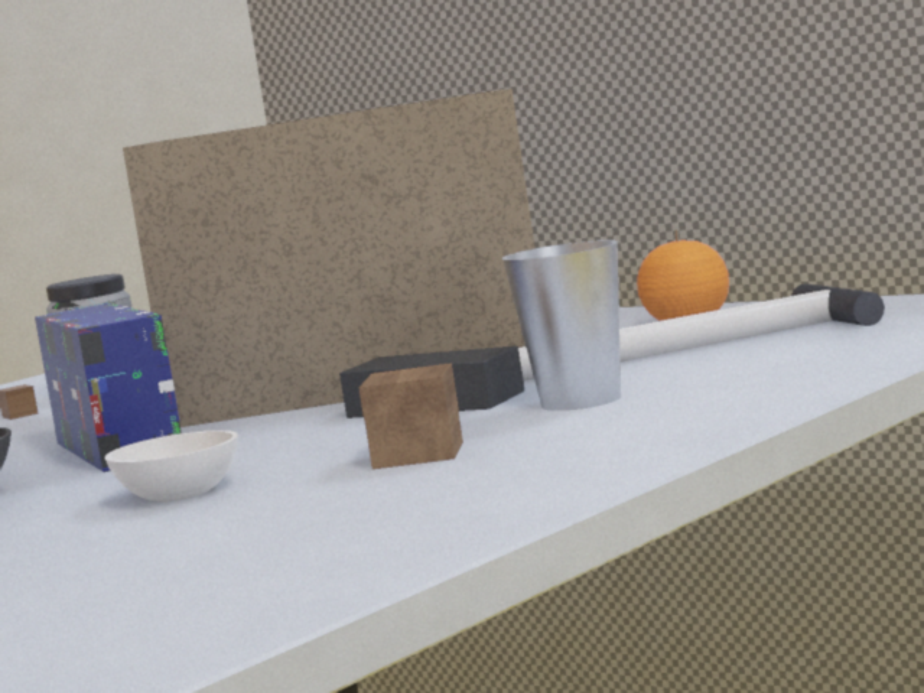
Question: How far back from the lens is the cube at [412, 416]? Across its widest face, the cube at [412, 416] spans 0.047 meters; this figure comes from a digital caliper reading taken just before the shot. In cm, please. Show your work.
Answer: Physical size ≈ 4.7 cm (from the question)
Opposite edges: (365, 423), (458, 410)
Size in the image = sqrt((458 - 365)^2 + (423 - 410)^2) = 94 px
Focal length ≈ 1880 px
Distance from the camera = focal length * physical size / size in the image = 1880 * 4.7 / 94 = 94.0 cm
